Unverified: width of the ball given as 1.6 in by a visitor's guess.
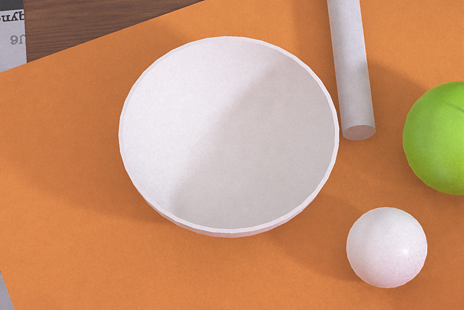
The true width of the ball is 2.2 in.
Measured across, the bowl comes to 6.2 in.
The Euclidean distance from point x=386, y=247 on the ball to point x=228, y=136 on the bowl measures 6.4 in.
